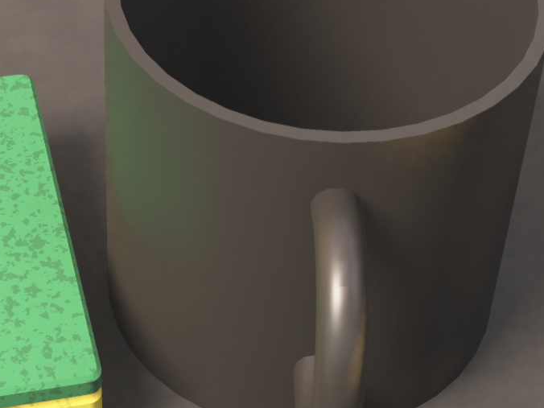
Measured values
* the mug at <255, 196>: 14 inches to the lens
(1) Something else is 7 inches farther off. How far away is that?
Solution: 21 inches
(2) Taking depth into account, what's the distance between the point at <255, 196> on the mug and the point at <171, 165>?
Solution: 0.7 inches
